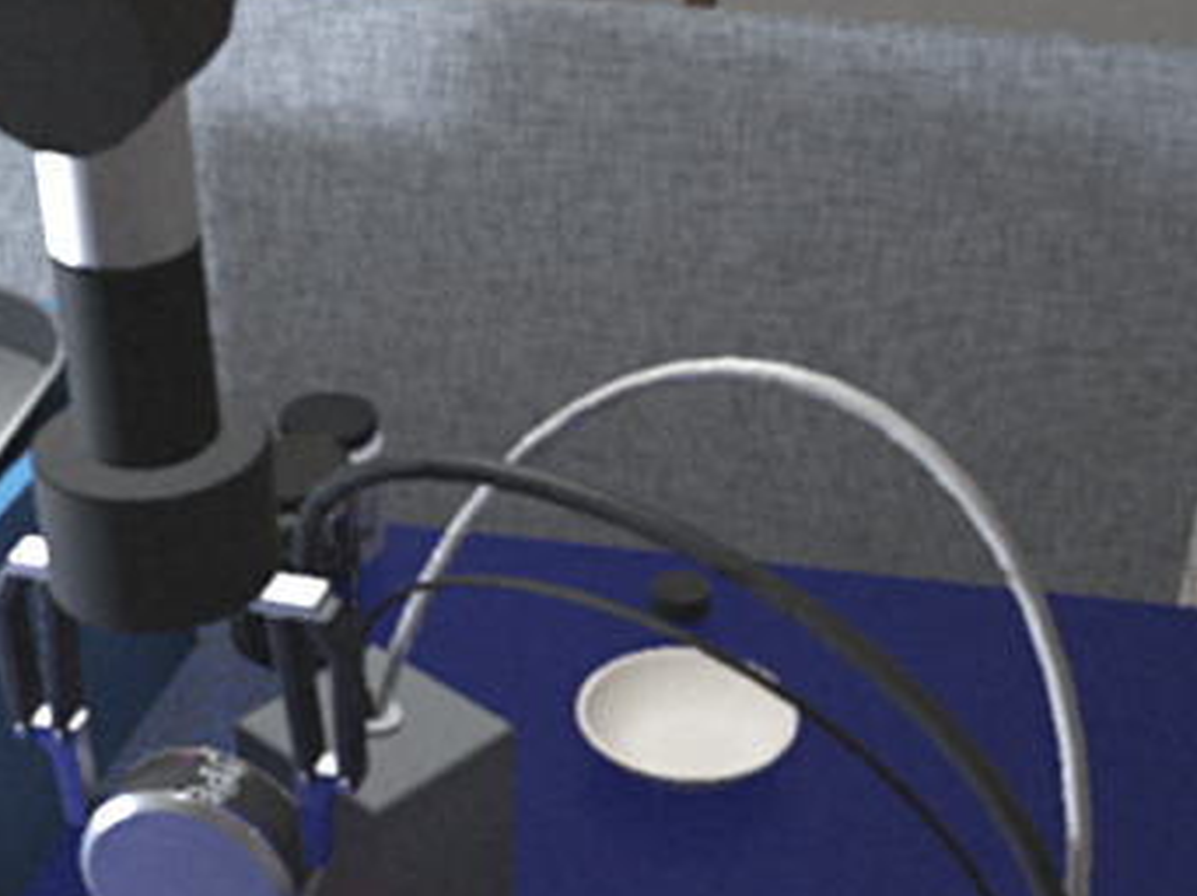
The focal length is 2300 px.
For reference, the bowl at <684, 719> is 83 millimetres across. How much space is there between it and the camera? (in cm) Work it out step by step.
Real span ≈ 8.3 cm (given)
Opposite edges: (593, 678), (768, 765)
Span in the image = √((768 − 593)² + (765 − 678)²) = 195 px
Depth = focal length × real span ÷ span in the image = 2300 × 8.3 ÷ 195 = 97.9 cm
